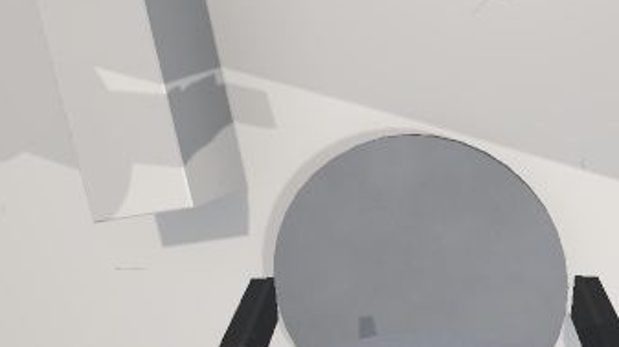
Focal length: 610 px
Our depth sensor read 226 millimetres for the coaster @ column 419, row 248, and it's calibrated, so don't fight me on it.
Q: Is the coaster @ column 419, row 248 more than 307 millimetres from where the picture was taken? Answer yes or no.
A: No.
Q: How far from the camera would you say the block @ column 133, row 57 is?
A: 210 millimetres.
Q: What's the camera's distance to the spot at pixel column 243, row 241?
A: 256 millimetres.
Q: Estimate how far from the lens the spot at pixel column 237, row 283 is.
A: 260 millimetres.
